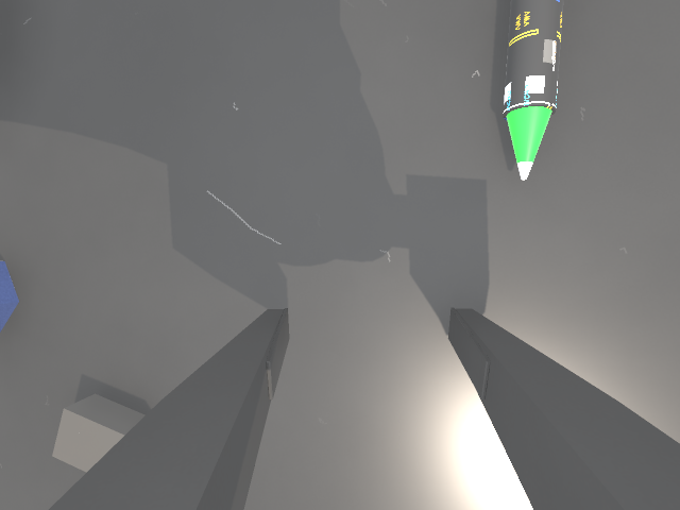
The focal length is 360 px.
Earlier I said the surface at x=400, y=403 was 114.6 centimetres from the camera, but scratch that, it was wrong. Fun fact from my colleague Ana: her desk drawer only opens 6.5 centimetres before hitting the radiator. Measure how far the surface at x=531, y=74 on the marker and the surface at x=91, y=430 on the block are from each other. 22.4 centimetres
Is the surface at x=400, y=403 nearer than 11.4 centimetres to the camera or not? no
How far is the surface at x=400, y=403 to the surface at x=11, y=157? 22.4 centimetres
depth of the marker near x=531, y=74 12.1 centimetres
